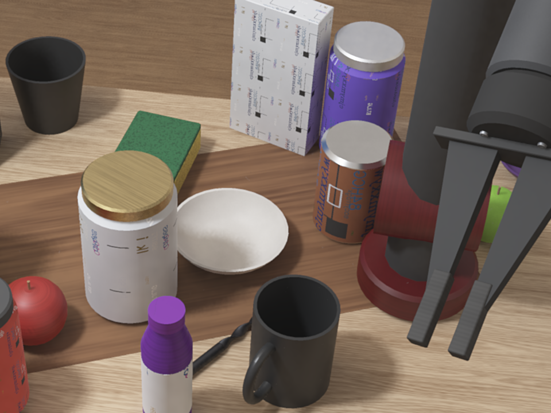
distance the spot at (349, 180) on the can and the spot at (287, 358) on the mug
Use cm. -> 21.7
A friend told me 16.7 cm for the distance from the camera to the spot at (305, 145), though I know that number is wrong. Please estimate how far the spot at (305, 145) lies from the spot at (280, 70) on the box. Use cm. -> 9.6
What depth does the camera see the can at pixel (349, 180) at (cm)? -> 109.3
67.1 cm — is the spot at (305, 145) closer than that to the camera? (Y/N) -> N
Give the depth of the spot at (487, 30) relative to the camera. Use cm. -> 84.2
